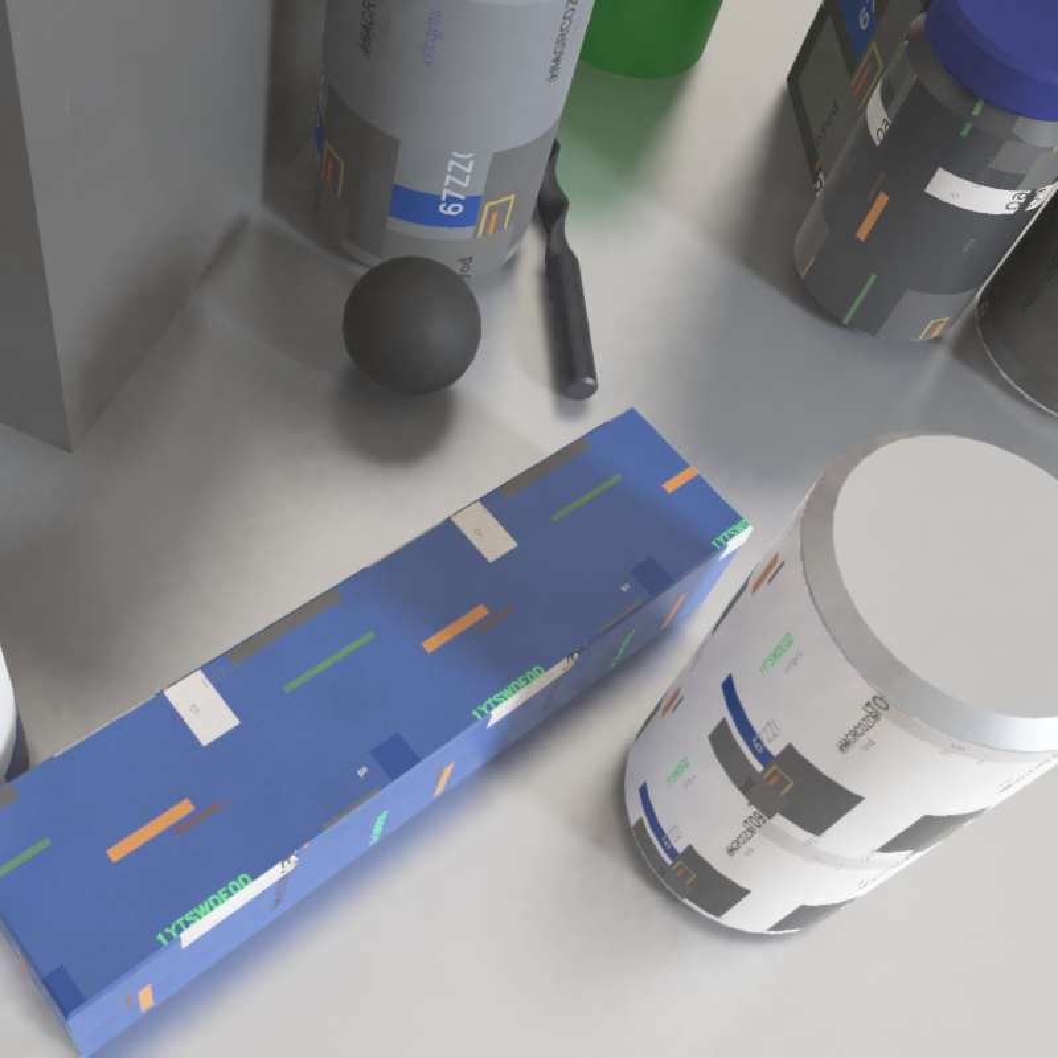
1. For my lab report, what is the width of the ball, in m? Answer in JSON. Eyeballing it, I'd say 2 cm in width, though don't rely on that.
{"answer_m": 0.038}
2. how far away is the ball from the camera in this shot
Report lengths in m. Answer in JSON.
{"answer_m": 0.342}
